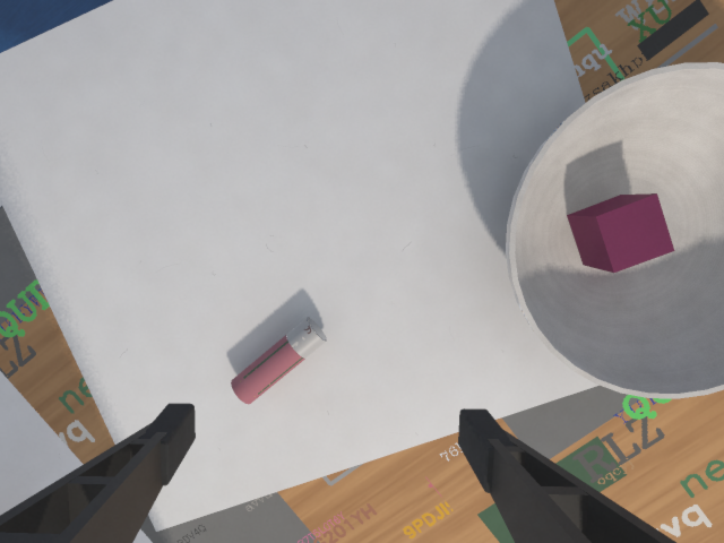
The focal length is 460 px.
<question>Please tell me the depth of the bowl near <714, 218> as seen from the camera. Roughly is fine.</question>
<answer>approximately 31 cm</answer>
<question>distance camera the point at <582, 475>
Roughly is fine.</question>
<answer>approximately 34 cm</answer>
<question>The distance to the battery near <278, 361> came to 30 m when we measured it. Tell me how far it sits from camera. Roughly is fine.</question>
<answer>It looks closer to 30 cm, so I'd double-check that 30 m.</answer>
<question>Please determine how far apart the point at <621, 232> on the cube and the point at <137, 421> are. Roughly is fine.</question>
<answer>approximately 34 cm</answer>
